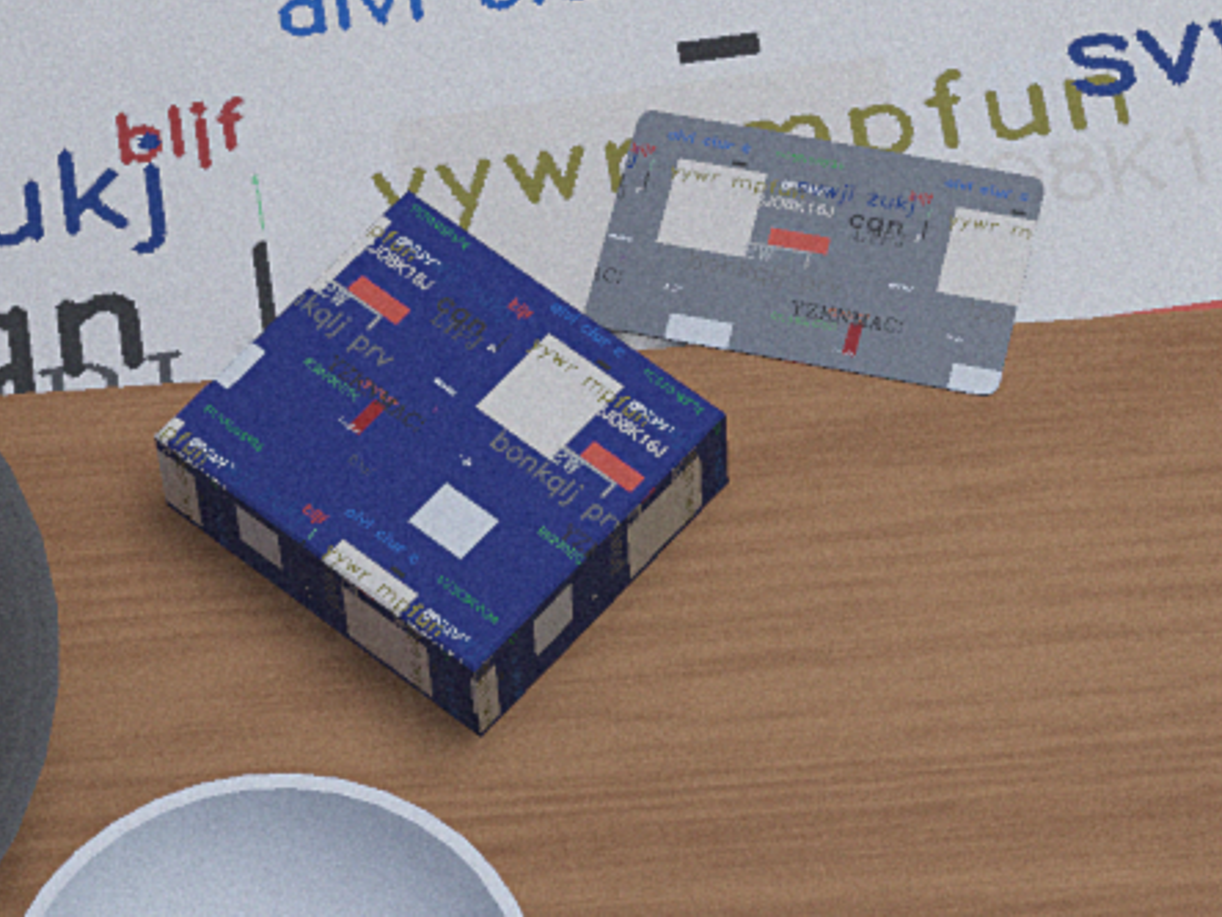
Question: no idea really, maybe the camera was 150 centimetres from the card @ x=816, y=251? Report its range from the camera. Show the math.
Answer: True size ≈ 8.5 cm
Edge pixels: (612, 215), (1019, 288)
Apparent size = √((1019 - 612)² + (288 - 215)²) = 413 px
Focal length ≈ 6420 px
Distance = focal length · true size / apparent size = 6420 · 8.5 / 413 = 132.1 cm
